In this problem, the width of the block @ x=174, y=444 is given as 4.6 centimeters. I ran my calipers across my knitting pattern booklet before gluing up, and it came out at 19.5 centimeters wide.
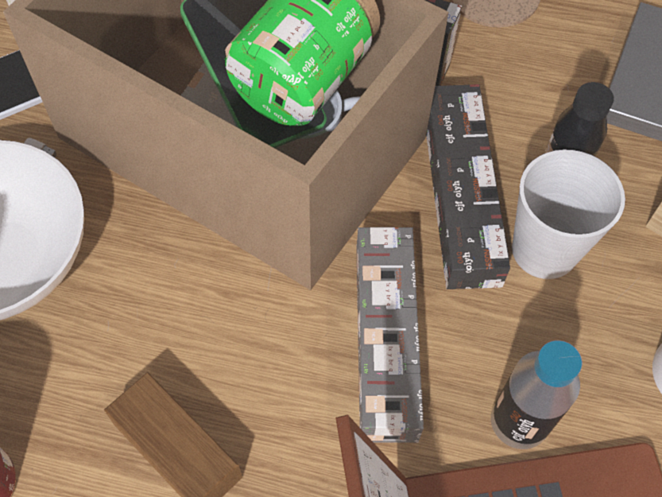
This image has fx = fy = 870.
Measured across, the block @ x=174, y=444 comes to 4.6 centimeters.
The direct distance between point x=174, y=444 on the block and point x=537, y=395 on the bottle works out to 26.9 centimeters.
